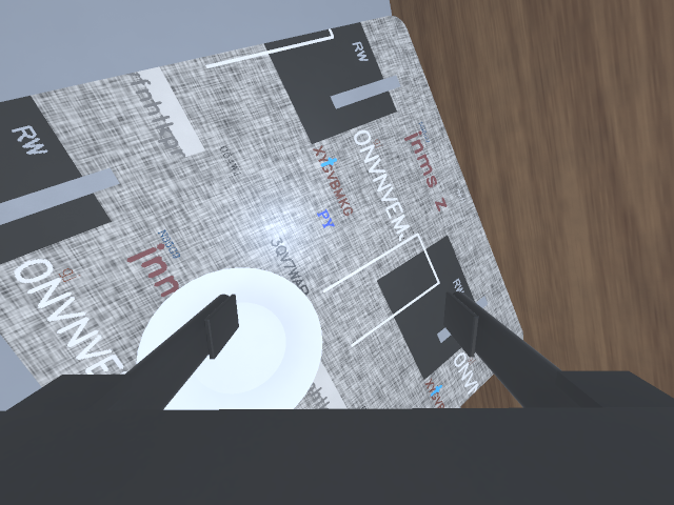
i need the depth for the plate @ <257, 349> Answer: 225 millimeters
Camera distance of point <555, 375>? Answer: 69 millimeters
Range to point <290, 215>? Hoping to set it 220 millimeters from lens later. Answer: 240 millimeters
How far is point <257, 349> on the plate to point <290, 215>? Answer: 126 millimeters
